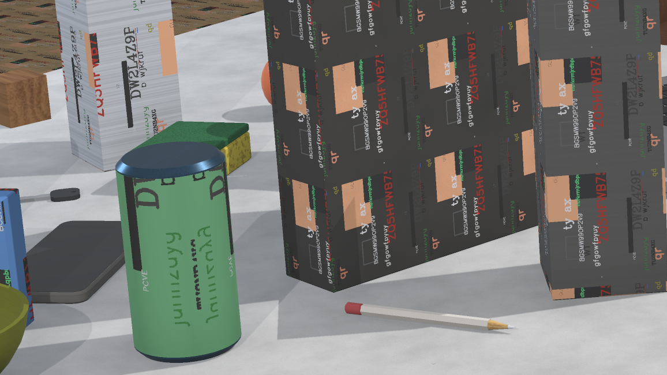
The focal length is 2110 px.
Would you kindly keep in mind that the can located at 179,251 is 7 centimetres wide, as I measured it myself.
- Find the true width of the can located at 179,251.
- 7 centimetres
